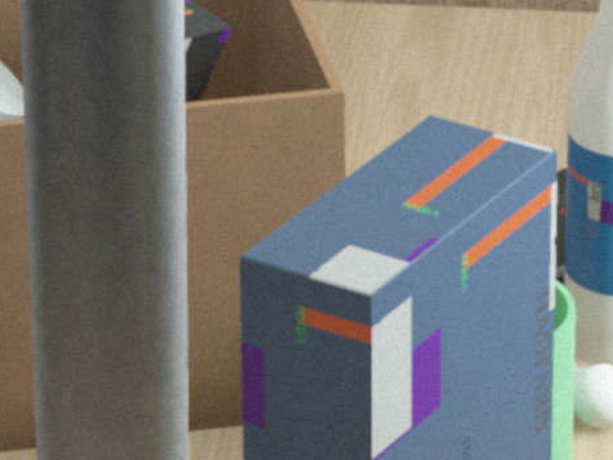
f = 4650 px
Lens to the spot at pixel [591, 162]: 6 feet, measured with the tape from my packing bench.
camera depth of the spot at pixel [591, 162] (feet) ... 6
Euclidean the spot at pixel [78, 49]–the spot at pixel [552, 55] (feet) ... 3
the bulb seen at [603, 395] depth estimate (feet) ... 6
